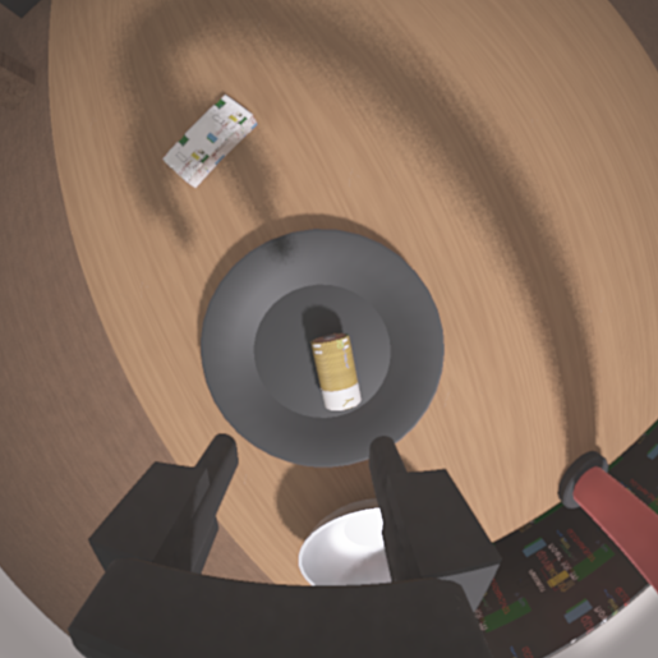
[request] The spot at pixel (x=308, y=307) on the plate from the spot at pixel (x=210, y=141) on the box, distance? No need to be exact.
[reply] about 18 cm
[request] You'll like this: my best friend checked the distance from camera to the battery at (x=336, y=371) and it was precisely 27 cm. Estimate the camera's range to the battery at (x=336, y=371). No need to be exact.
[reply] 27 cm
